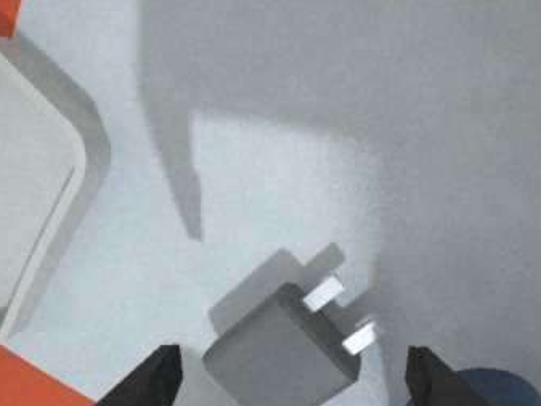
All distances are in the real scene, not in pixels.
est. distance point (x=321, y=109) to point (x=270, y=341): 8.5 centimetres.
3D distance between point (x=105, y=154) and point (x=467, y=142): 14.2 centimetres.
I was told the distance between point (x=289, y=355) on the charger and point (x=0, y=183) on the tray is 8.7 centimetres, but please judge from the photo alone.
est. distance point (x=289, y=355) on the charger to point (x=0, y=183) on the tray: 16.2 centimetres.
